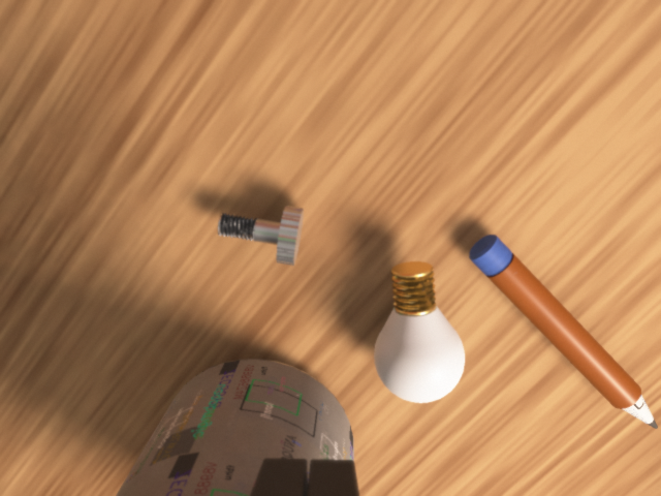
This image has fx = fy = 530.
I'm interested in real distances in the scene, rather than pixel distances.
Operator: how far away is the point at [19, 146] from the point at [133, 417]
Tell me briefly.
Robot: Straight line: 110 millimeters.
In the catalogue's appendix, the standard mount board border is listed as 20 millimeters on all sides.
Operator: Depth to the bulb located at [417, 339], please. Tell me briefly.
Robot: 167 millimeters or so.
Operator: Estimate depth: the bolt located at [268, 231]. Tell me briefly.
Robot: About 172 millimeters.
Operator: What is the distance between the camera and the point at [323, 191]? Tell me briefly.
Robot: Around 181 millimeters.
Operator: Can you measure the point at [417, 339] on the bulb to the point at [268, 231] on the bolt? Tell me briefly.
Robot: 59 millimeters or so.
